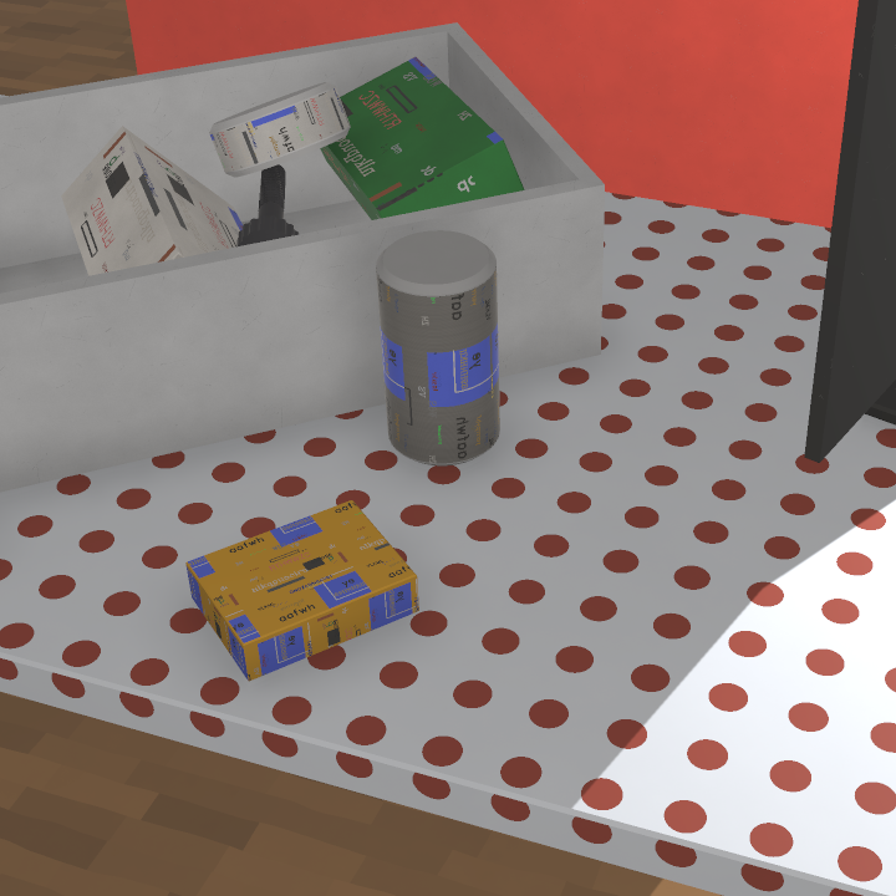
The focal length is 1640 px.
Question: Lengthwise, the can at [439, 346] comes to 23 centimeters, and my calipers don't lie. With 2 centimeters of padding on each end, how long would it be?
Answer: 27 centimeters

